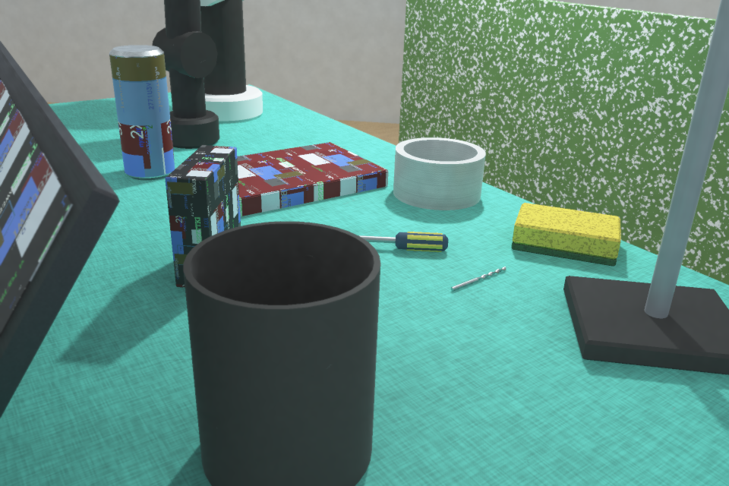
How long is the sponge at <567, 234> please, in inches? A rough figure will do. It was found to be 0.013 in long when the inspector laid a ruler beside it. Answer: I think there's been a mix-up: it looks like 3 in, not 0.013 in.
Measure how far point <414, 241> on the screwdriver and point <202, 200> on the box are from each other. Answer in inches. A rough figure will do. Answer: roughly 7 in
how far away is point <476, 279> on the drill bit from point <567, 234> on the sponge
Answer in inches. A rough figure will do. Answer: roughly 4 in
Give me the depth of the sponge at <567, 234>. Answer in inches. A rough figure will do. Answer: roughly 22 in
